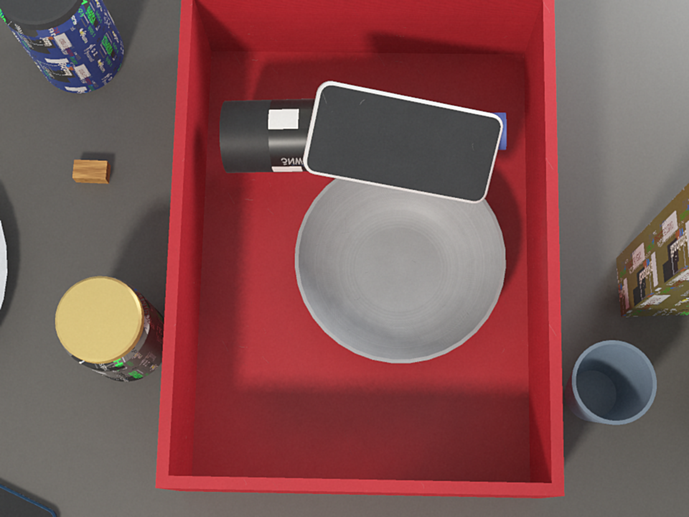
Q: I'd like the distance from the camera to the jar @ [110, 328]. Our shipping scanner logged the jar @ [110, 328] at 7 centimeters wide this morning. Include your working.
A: Actual size ≈ 7.0 cm (from the question)
Edges: (79, 362), (143, 296)
Apparent size = √((143 - 79)² + (362 - 296)²) = 92 px
Focal length ≈ 1170 px
Distance = focal length × actual size / apparent size = 1170 × 7.0 / 92 = 89.0 cm
